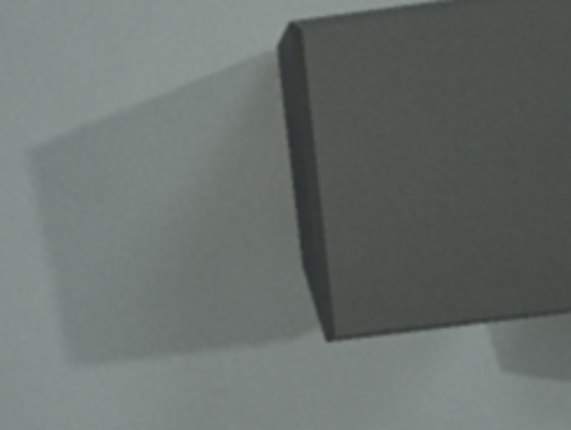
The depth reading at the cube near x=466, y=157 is 73 mm.
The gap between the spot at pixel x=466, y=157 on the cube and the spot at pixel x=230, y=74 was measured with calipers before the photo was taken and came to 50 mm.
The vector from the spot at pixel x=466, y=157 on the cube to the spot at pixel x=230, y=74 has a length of 50 mm.
